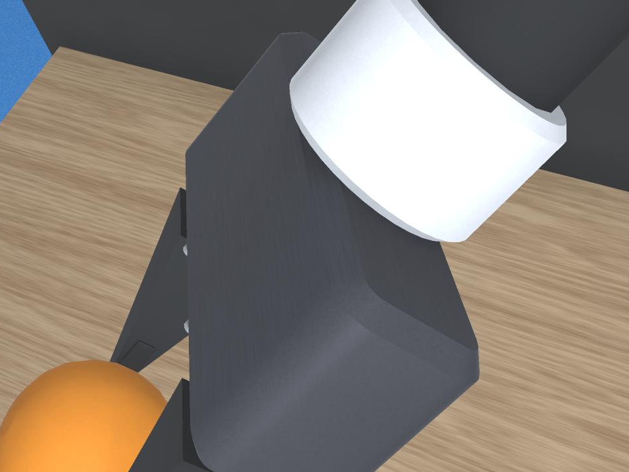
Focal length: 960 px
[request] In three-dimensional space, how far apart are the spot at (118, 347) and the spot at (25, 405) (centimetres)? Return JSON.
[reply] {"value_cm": 4.5}
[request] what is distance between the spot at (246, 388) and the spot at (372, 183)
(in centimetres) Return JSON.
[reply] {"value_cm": 5.5}
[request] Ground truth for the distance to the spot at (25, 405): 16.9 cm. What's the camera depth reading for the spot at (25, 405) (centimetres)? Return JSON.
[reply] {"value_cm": 16.9}
